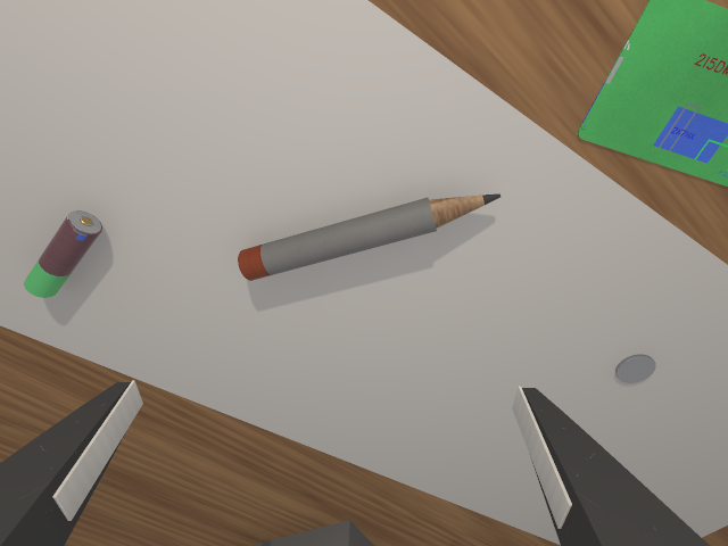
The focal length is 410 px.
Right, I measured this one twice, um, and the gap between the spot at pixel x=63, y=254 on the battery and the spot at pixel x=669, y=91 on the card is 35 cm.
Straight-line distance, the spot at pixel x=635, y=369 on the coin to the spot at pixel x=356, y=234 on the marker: 23.9 cm.
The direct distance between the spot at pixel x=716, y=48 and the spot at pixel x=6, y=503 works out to 32.2 cm.
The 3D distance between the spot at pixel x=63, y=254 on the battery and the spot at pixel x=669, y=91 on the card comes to 35 cm.
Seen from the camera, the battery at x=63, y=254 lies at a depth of 24.6 cm.
